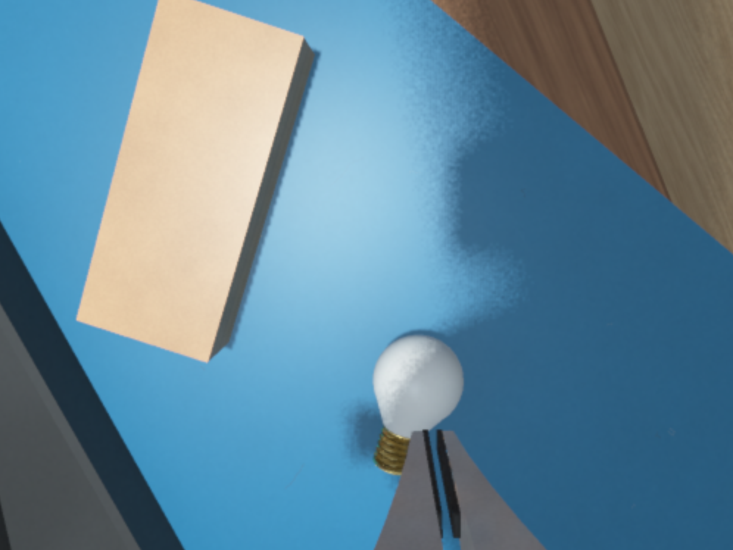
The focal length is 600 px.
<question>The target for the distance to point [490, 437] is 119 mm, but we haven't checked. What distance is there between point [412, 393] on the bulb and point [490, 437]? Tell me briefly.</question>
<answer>Roughly 50 mm in a straight line.</answer>
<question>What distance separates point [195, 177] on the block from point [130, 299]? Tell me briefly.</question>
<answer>Roughly 44 mm.</answer>
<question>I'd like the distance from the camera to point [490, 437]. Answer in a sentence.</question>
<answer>The camera is 218 mm from point [490, 437].</answer>
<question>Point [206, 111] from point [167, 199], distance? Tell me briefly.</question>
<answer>Just about 30 mm.</answer>
